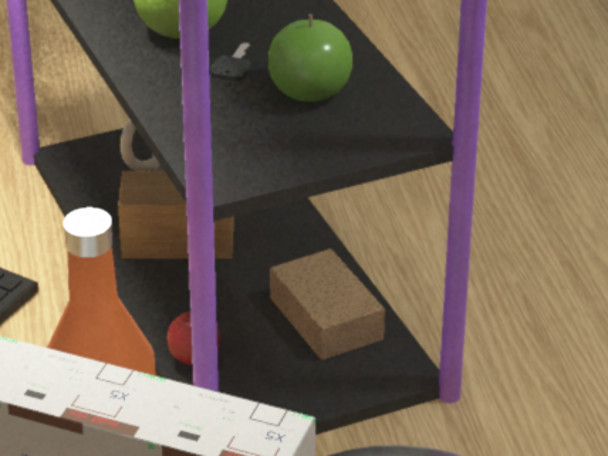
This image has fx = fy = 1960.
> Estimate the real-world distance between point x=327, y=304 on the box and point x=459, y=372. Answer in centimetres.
12
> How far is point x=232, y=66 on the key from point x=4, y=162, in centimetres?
40
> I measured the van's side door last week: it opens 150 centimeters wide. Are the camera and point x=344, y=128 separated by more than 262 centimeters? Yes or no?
no
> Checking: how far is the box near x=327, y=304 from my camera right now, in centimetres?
159
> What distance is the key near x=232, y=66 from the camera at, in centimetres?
151
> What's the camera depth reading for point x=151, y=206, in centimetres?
166
